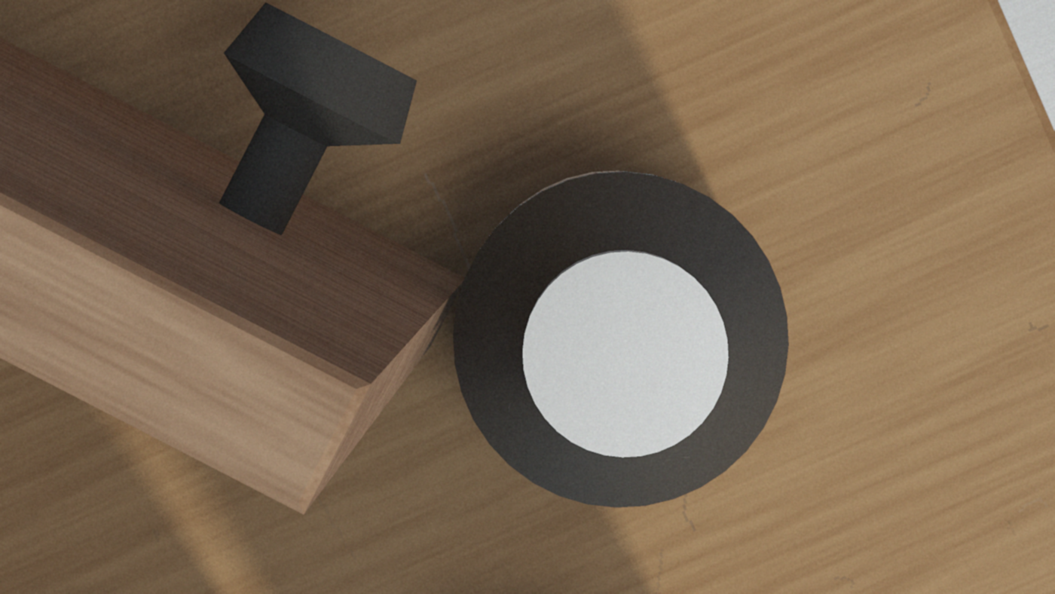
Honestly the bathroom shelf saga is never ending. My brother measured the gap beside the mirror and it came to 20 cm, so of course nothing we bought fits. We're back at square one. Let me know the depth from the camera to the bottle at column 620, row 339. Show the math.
Physical size ≈ 5.3 cm
Opposite edges: (471, 264), (770, 414)
Size in the image = √((770 − 471)² + (414 − 264)²) = 335 px
Focal length ≈ 4090 px
Depth = focal length × physical size ÷ size in the image = 4090 × 5.3 ÷ 335 = 64.7 cm
